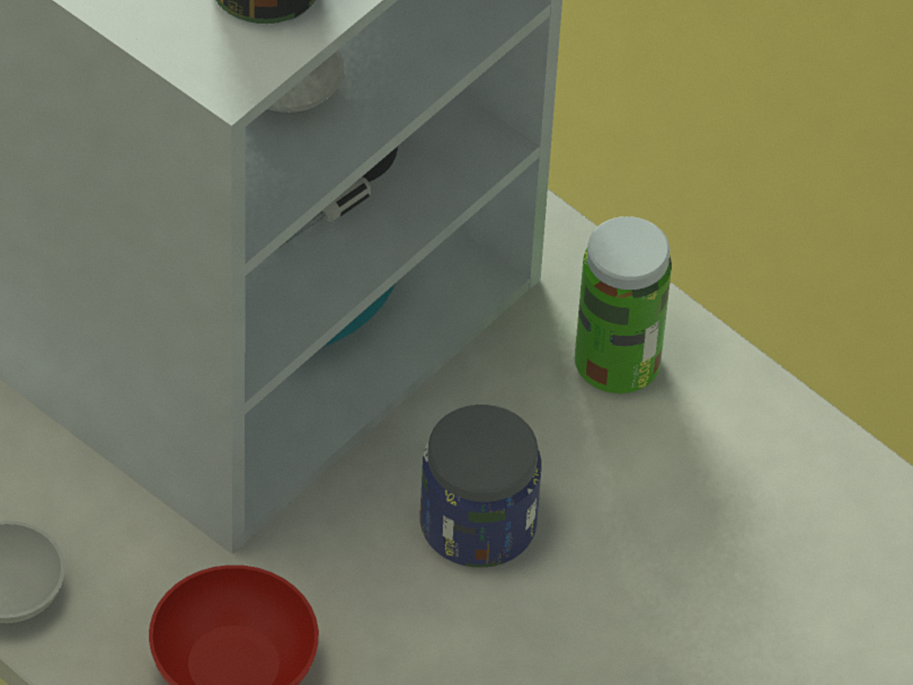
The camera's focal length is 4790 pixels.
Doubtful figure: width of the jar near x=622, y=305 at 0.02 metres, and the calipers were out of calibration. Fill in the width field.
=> Roughly 0.06 metres.
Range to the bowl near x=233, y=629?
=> Approximately 3.49 metres.
